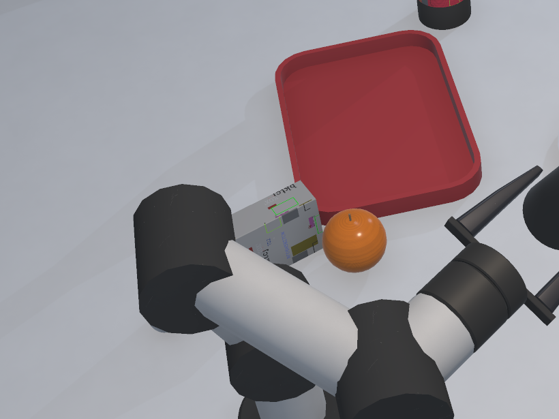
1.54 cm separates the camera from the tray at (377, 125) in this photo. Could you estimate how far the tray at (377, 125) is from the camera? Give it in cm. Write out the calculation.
1.54 cm can't be right, so I'll go by the picture.
True span ≈ 23.1 cm
Opposite edges: (287, 145), (463, 108)
Span in the image = √((463 − 287)² + (145 − 108)²) = 180 px
Focal length ≈ 1200 px
Depth = focal length × true span / span in the image = 1200 × 23.1 / 180 = 154.0 cm
